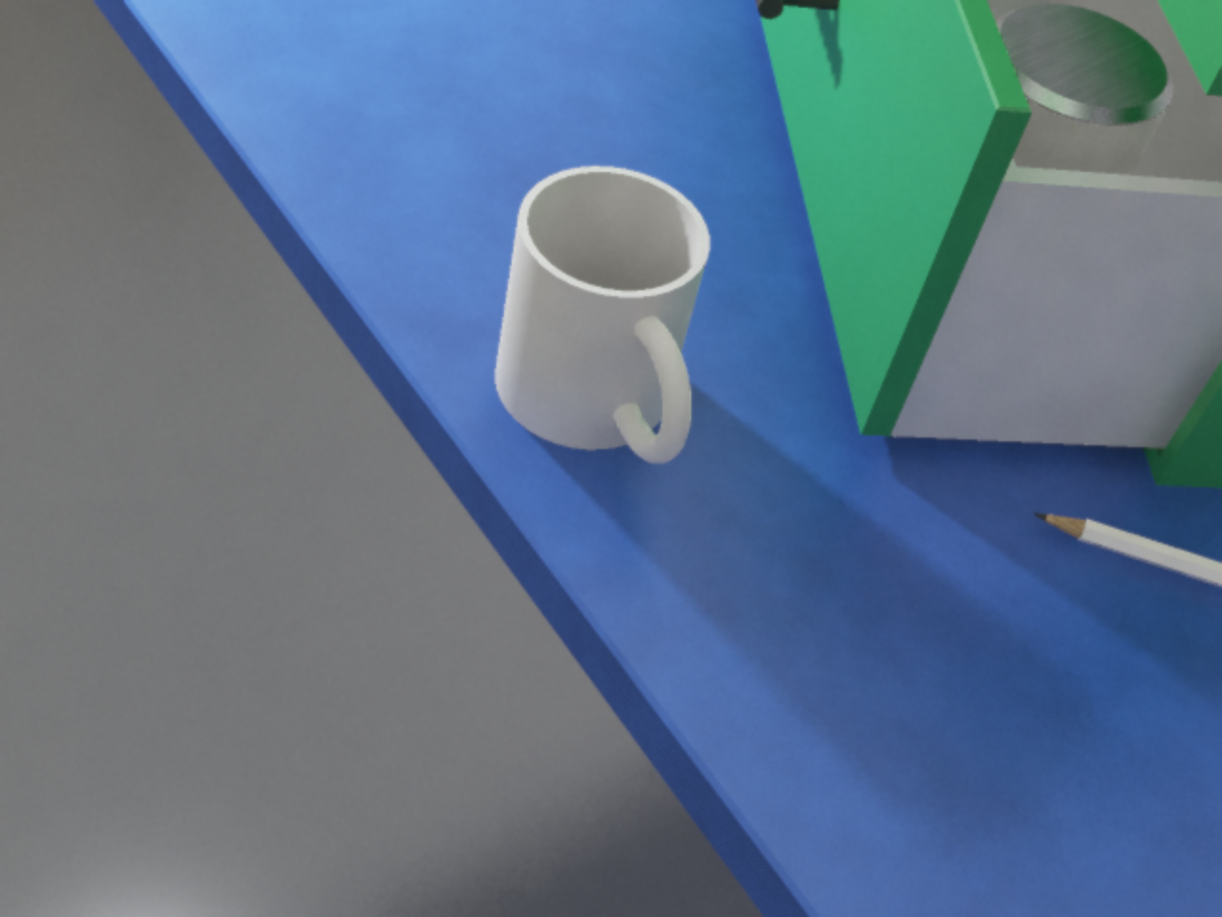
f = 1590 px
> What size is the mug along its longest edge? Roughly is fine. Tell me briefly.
10 centimeters, roughly.
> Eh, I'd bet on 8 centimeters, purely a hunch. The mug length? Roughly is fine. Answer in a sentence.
It's about 10 centimeters long.
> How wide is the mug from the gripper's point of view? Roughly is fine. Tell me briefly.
The mug: about 7 centimeters.
